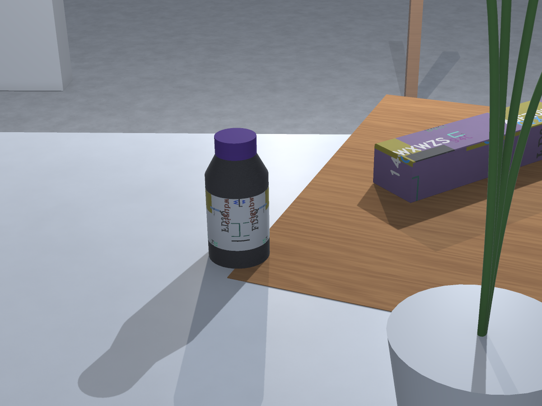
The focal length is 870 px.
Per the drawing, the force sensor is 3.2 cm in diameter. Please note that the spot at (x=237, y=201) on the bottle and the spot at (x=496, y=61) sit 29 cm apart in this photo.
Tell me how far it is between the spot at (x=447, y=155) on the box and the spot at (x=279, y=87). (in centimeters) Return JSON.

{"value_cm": 262}

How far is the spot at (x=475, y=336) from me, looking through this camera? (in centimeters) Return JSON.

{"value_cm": 42}

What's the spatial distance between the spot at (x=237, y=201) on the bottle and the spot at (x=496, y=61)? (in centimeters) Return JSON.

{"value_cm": 29}

